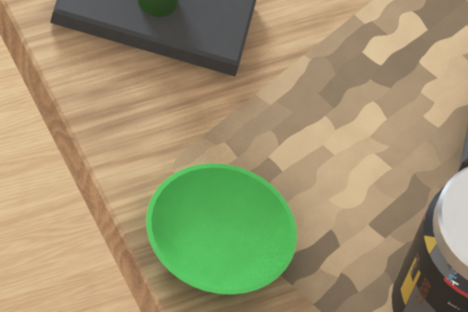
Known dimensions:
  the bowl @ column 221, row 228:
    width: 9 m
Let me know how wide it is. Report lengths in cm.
I think there's been a mix-up: it looks like 9cm, not 9 m.
